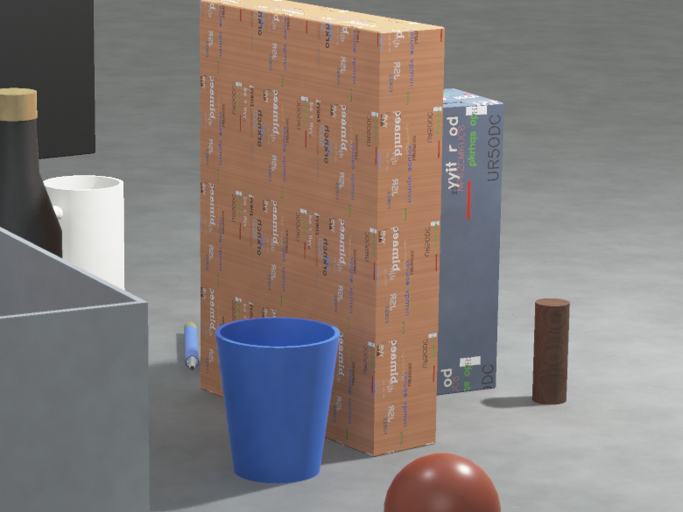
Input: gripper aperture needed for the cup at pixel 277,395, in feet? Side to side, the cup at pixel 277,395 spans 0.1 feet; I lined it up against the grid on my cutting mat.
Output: 0.1 feet
